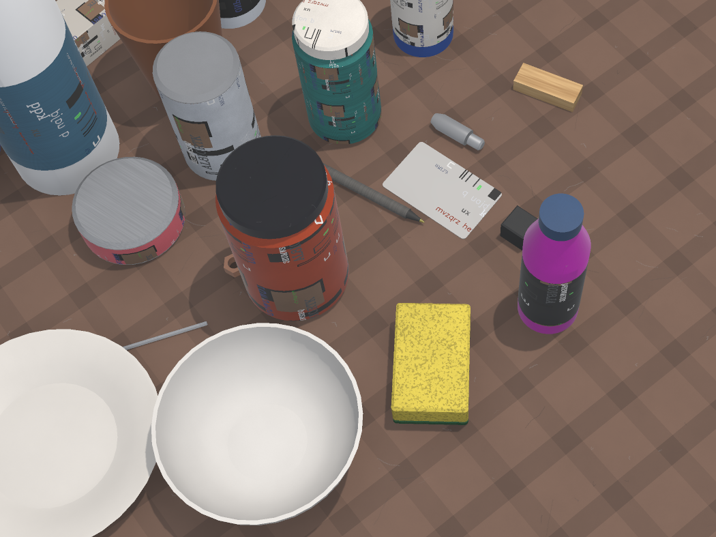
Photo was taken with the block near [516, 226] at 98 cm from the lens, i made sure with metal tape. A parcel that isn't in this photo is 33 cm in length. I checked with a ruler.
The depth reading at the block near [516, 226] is 98 cm.
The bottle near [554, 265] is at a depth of 86 cm.
